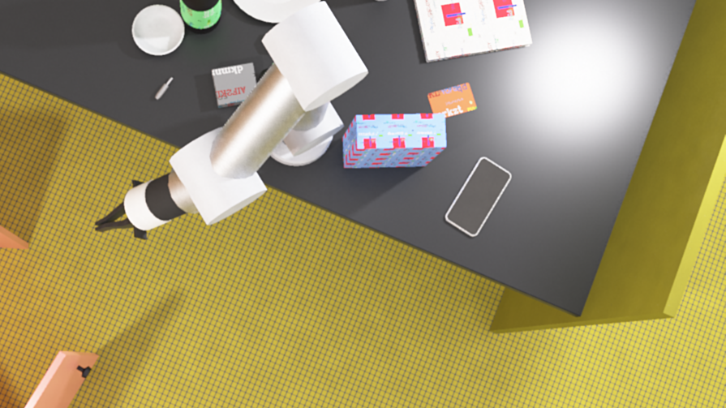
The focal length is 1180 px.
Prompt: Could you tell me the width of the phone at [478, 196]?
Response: 0.07 m.

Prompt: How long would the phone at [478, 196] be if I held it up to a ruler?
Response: 0.14 m.

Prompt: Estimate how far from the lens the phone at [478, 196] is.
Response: 2.27 m.

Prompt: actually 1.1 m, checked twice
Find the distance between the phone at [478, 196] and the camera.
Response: 1.1 m.

